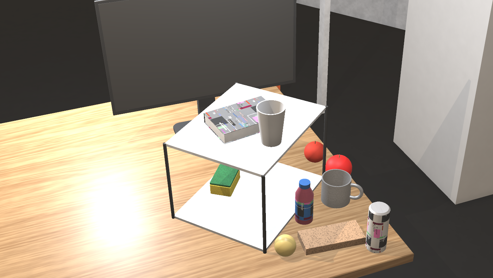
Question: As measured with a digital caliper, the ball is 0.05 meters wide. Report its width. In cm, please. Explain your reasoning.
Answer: Actual size: about 5.0 cm (your figure)
Answer: 5.0 cm
